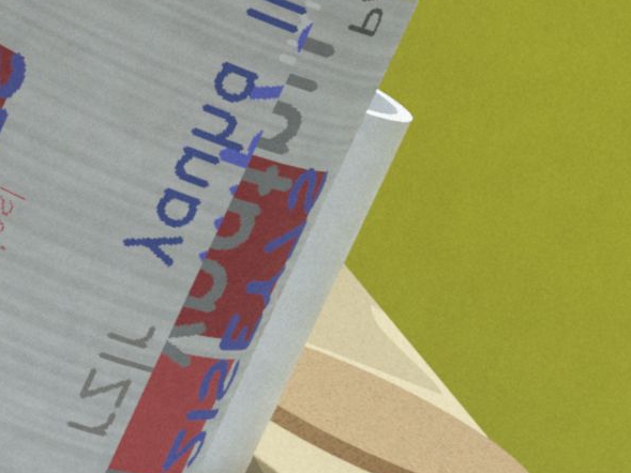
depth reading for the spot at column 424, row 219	148.1 in
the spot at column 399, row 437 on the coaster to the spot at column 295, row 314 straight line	4.9 in
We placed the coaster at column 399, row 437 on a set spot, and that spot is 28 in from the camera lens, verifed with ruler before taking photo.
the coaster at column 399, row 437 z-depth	28 in
